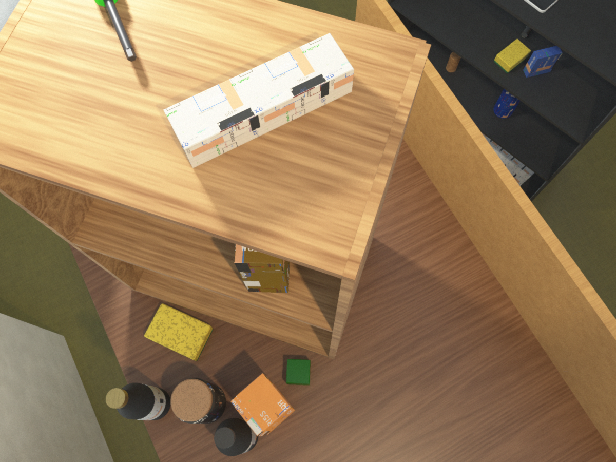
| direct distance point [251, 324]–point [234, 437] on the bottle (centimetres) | 30 |
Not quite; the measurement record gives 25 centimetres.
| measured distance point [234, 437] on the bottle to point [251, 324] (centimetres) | 25 |
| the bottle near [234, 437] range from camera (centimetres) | 74 |
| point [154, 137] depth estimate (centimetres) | 48 |
